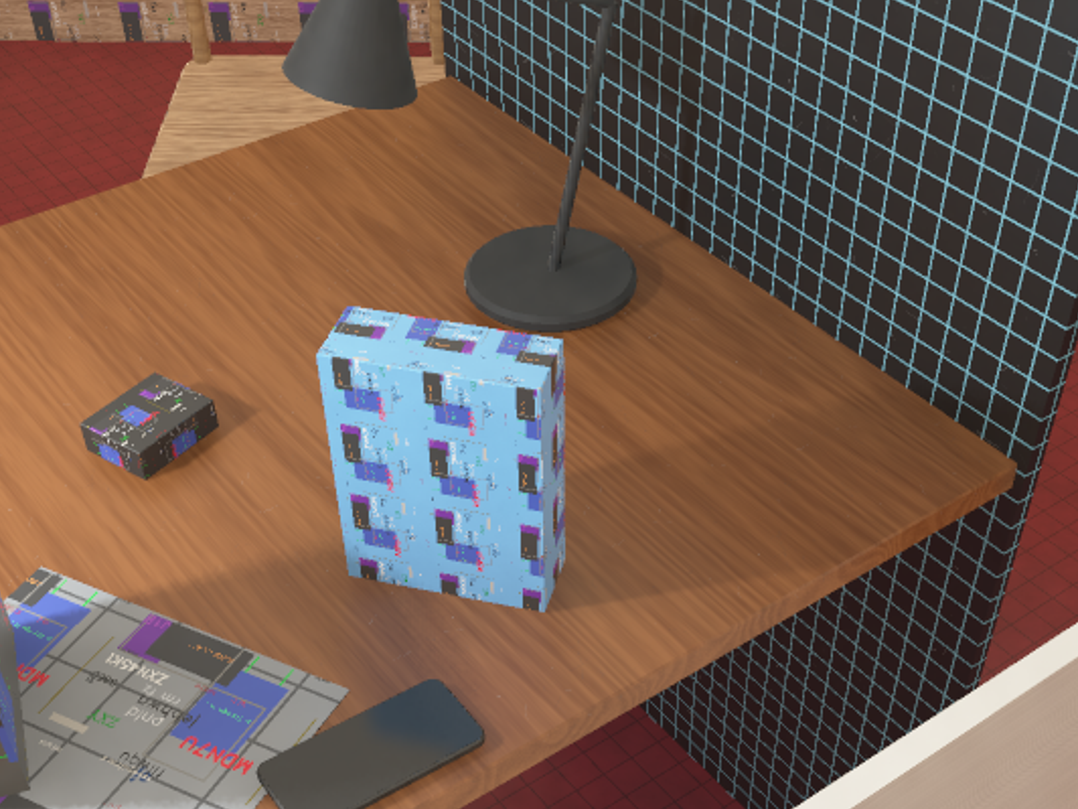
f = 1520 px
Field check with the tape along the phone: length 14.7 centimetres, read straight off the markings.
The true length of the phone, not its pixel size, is 14.7 centimetres.
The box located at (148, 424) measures 9.4 centimetres across.
